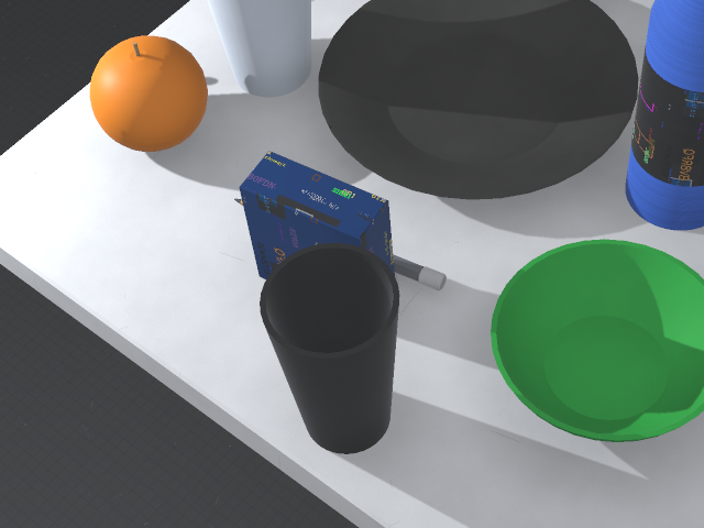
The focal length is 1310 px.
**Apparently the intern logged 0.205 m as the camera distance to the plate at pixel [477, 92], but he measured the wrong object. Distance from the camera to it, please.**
Approximately 0.829 m.

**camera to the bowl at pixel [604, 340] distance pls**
Approximately 0.713 m.

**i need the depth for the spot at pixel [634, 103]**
Approximately 0.79 m.

